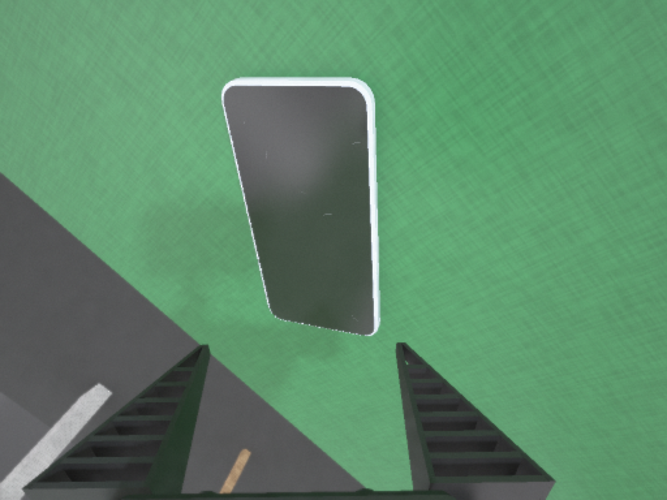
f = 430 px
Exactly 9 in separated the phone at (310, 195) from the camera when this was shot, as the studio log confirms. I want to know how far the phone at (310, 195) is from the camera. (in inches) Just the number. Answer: 9
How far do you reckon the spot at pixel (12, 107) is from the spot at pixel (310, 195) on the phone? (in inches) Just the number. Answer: 8
